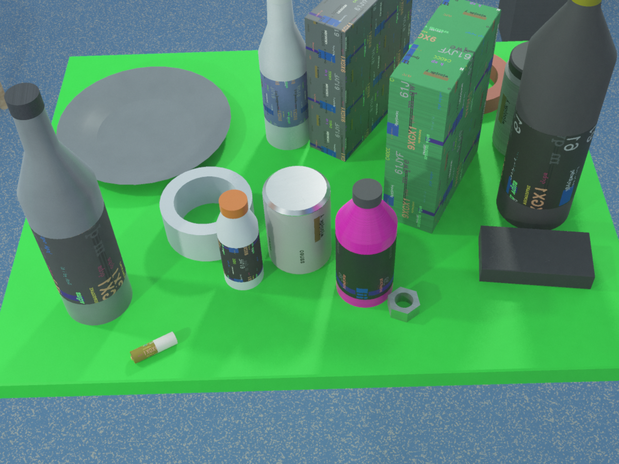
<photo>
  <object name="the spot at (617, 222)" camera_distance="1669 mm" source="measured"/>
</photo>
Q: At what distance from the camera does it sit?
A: 1669 mm
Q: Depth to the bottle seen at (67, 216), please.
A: 629 mm
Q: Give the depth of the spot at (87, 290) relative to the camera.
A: 696 mm
